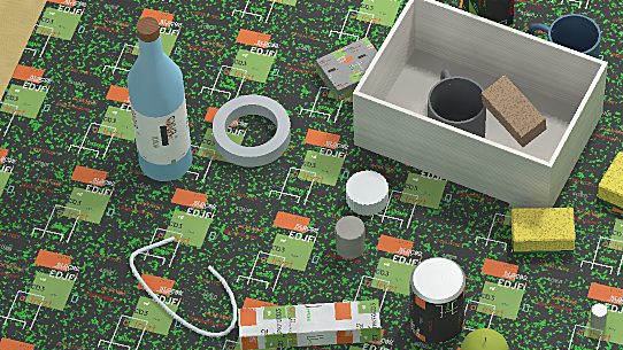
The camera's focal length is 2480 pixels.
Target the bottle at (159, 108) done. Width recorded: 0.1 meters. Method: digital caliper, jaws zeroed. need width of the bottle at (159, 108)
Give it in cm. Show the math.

Physical size = 10.0 cm (given)
Answer: 10.0 cm
